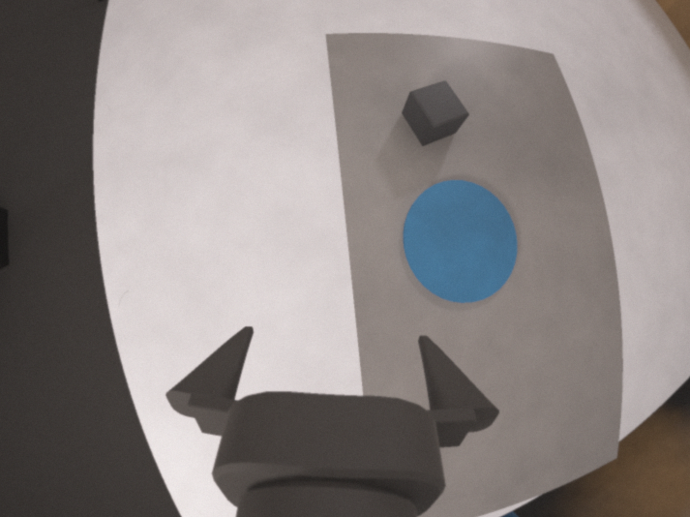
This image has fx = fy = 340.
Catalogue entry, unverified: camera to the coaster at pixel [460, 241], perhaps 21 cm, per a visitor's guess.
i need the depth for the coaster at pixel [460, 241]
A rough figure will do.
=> approximately 25 cm
